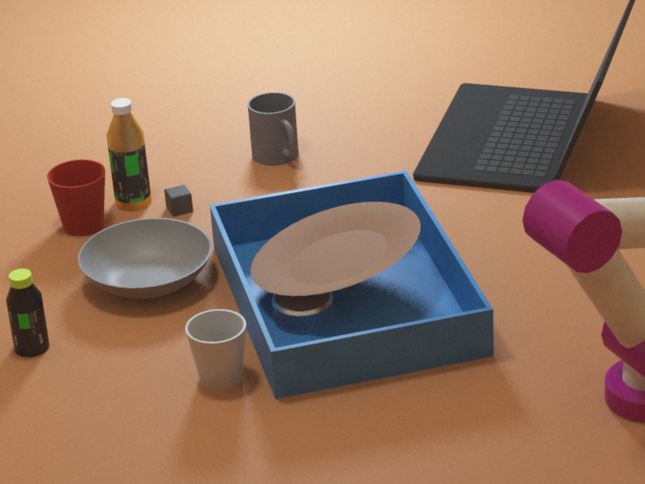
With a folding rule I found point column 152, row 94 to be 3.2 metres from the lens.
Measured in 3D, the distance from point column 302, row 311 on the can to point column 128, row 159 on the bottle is 0.45 metres.
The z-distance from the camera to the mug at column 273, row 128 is 2.92 metres.
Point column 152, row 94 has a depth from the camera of 3.2 metres.
